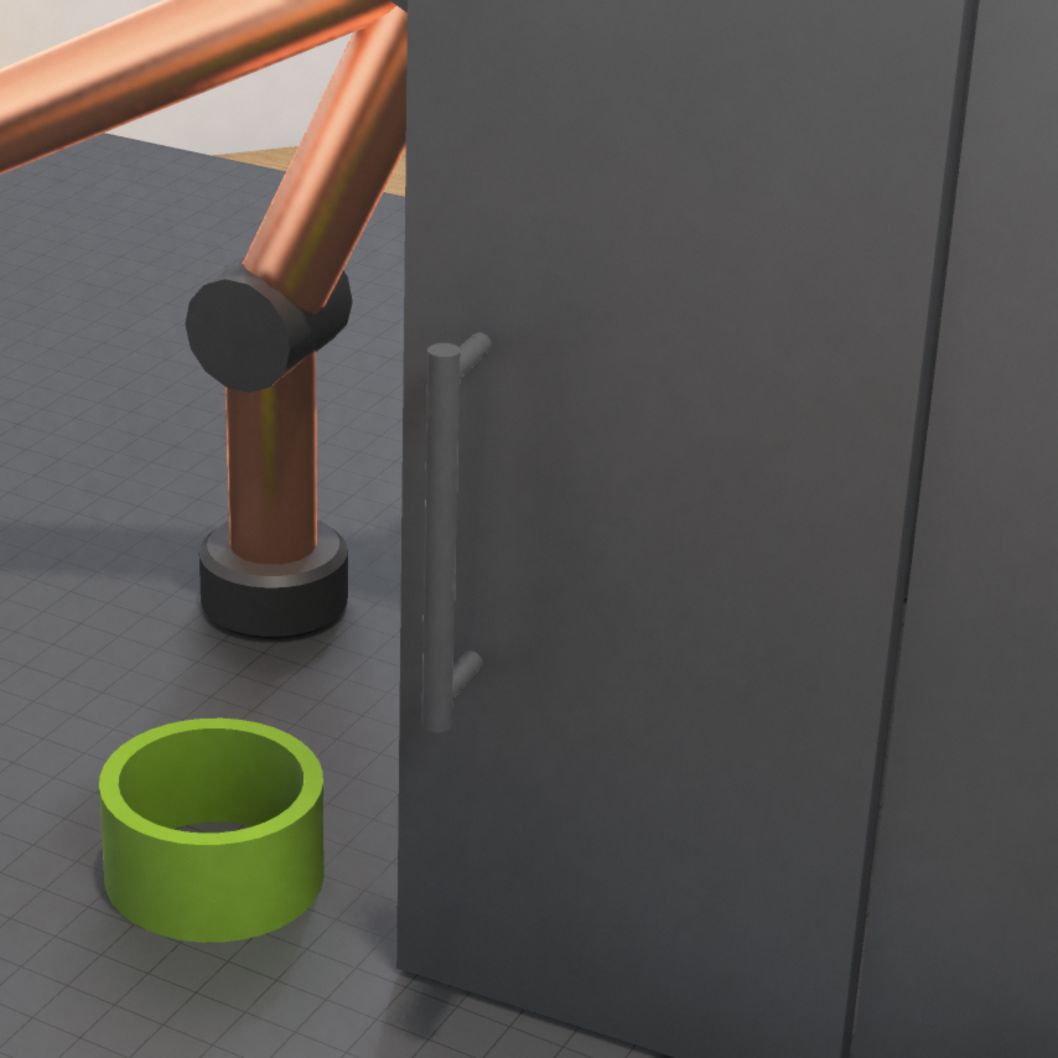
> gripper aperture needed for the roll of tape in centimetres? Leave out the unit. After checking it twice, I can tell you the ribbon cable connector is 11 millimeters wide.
8.9
